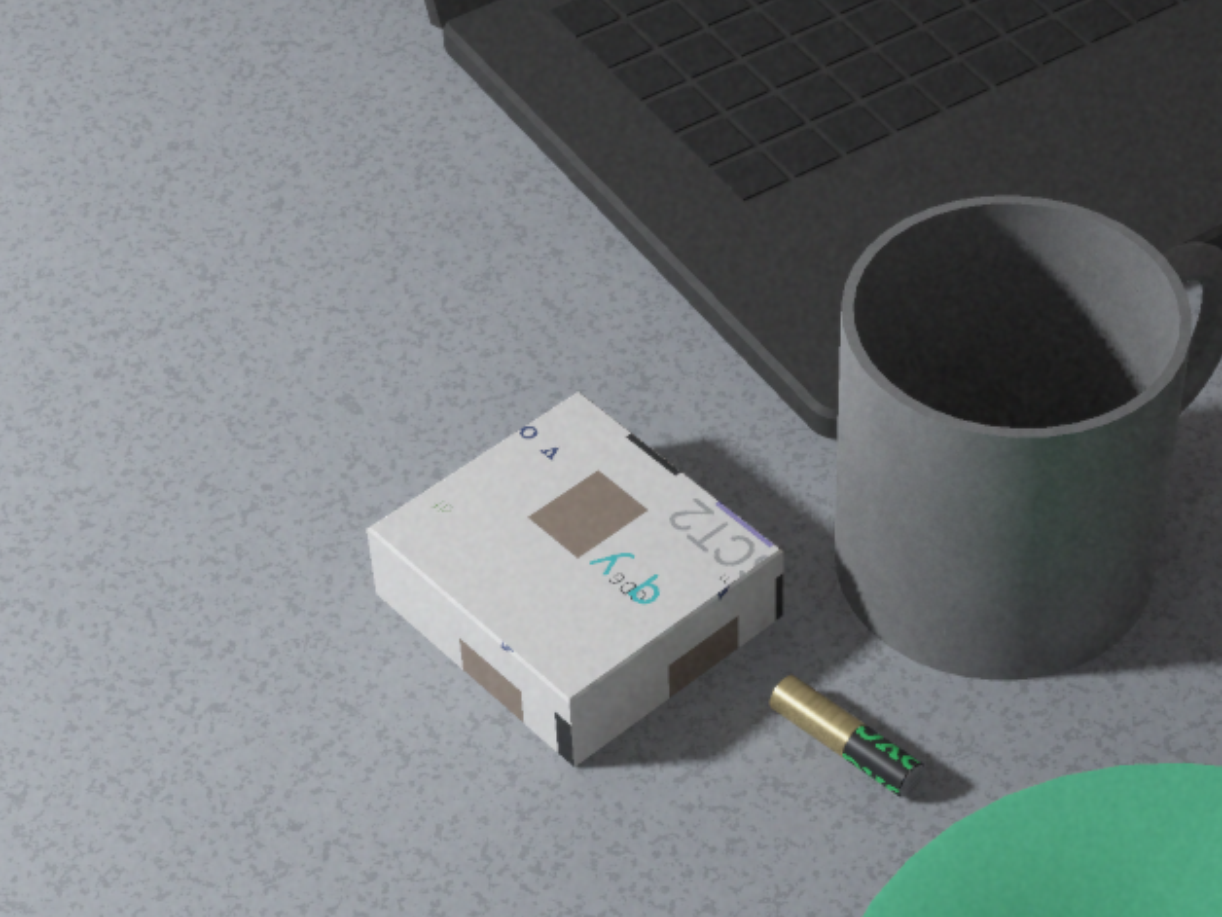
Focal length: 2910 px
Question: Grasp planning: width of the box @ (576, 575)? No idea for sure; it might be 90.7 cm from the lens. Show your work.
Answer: Depth ≈ 77.1 cm
Edge pixels: (462, 469), (697, 676)
Size in pixels = √((697 - 462)² + (676 - 469)²) = 313 px
Real size = depth × size in pixels / focal length = 77.1 × 313 / 2910 = 8.3 cm
